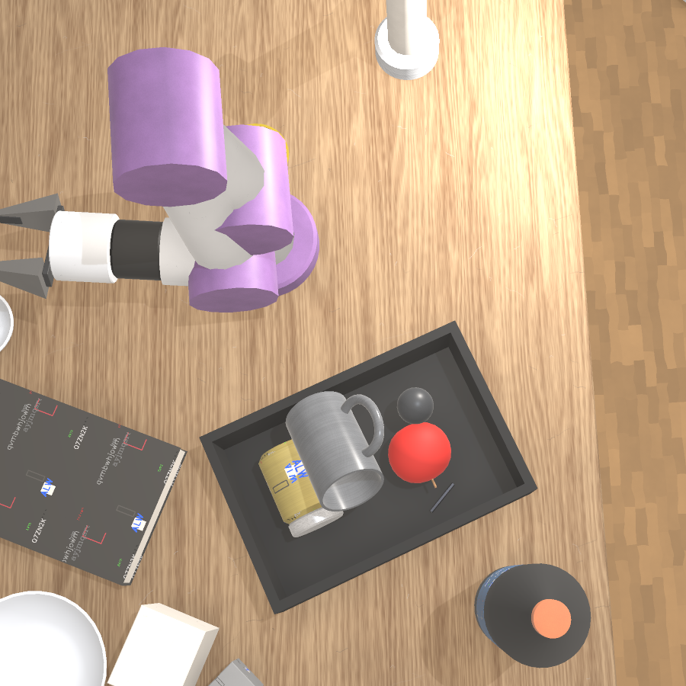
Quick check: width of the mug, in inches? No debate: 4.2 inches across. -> 4.2
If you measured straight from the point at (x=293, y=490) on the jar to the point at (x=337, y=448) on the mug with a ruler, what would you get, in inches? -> 4.3
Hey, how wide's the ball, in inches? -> 1.8
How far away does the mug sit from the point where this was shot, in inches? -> 47.5
